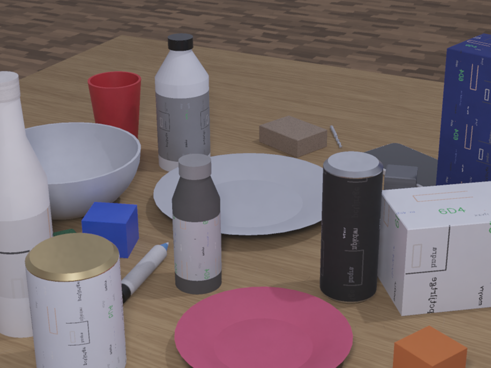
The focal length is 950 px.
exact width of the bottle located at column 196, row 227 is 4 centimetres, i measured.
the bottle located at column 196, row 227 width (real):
4 centimetres
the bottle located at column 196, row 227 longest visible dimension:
12.2 centimetres
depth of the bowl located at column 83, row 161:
102.9 centimetres
